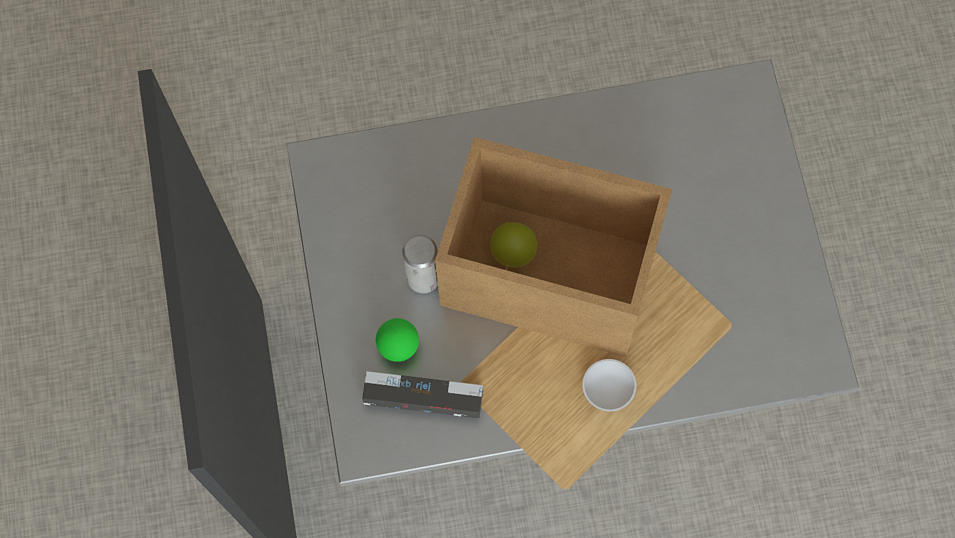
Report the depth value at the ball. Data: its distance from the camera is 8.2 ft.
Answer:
8.2 ft
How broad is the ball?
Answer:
0.2 ft
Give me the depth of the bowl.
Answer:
8.3 ft
